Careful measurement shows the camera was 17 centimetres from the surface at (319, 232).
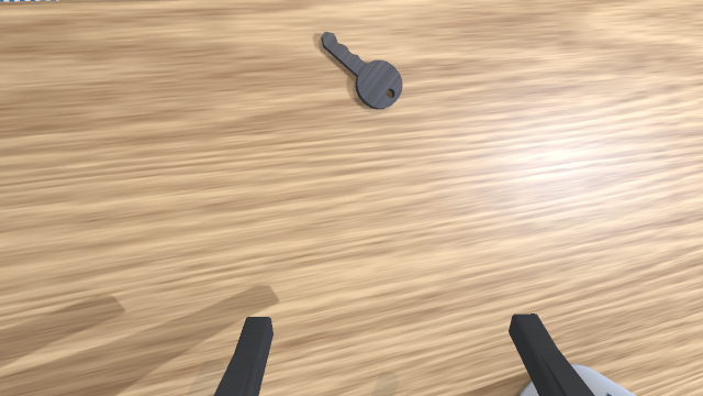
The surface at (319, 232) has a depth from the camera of 17 centimetres.
